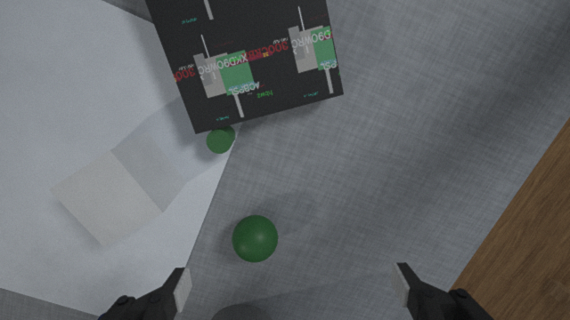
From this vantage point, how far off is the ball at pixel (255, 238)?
9.4 in

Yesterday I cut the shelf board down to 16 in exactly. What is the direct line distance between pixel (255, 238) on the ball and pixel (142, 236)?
4.9 in

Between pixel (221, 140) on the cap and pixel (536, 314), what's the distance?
84.7 in

